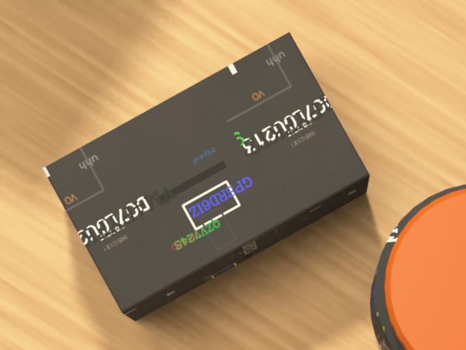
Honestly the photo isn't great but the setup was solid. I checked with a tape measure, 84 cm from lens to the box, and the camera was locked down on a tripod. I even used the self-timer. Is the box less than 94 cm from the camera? yes
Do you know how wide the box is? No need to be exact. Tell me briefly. 10 cm
